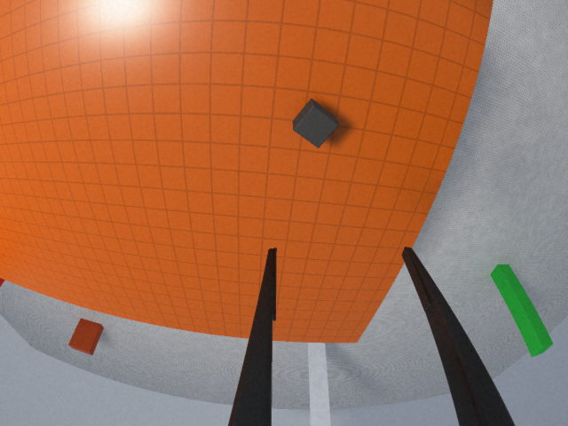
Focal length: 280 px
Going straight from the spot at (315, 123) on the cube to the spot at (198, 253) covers 29cm.
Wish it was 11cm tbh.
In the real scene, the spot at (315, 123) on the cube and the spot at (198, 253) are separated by 29cm, point to point.
